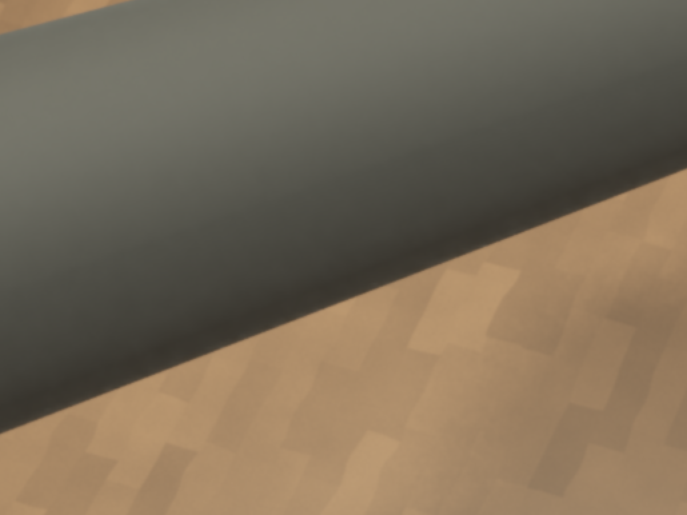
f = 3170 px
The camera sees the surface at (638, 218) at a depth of 94 cm.
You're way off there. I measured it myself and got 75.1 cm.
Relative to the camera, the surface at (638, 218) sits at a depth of 75.1 cm.
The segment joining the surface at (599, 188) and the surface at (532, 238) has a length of 32.1 cm.
